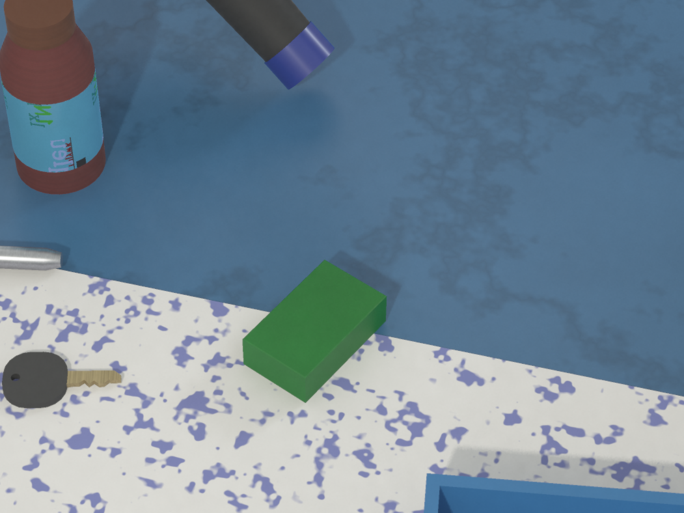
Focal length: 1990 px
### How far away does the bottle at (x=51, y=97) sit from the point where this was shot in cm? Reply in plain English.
Roughly 87.4 cm.

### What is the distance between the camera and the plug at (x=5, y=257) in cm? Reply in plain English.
Looks like 88.2 cm.

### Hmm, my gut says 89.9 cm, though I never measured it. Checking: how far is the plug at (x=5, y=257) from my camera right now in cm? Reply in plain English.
Roughly 88.2 cm from the viewpoint.

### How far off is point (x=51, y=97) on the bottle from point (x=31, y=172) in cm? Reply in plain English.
About 5.3 cm apart.

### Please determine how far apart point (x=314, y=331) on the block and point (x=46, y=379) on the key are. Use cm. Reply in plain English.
Just about 11.6 cm.

